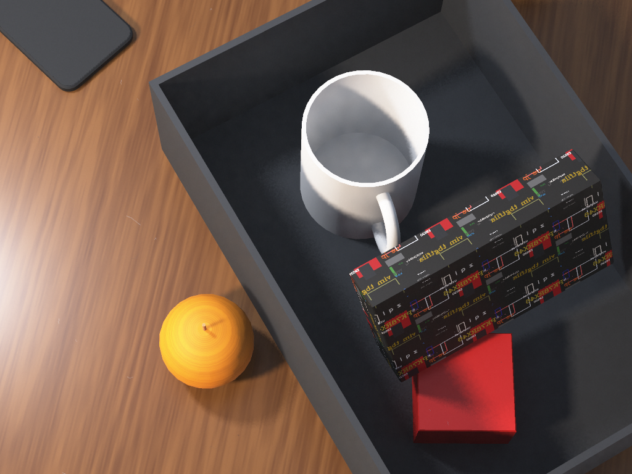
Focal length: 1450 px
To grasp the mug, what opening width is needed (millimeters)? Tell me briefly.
It's about 88 millimeters across.

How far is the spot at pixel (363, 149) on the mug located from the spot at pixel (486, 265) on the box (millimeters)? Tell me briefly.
roughly 198 millimeters

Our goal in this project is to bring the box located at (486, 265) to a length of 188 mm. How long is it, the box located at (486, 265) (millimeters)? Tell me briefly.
It's 182 millimeters long.

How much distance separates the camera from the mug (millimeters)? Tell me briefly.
It's about 1137 millimeters away.

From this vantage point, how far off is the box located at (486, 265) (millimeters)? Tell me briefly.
Around 978 millimeters.

